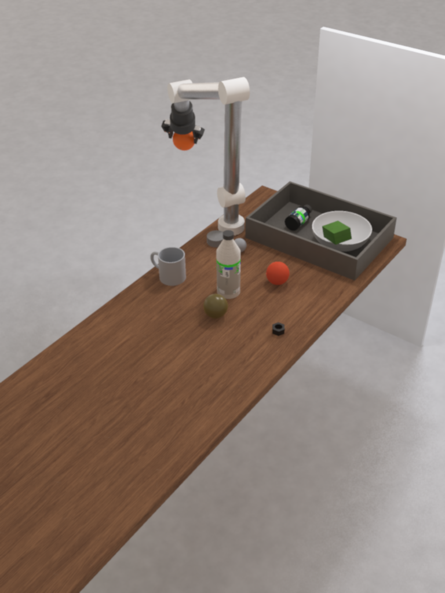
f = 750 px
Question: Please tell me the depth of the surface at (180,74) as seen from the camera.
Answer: 5.06m.

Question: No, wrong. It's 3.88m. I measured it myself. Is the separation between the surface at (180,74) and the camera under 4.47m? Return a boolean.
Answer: True

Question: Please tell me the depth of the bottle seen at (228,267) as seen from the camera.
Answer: 1.56m.

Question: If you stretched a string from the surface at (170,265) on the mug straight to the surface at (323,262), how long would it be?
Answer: 0.35m.

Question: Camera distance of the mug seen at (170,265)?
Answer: 1.62m.

